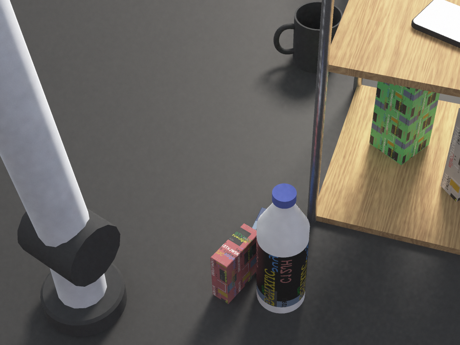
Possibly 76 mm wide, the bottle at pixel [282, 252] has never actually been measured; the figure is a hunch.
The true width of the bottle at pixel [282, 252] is 66 mm.
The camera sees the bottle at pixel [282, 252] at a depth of 1056 mm.
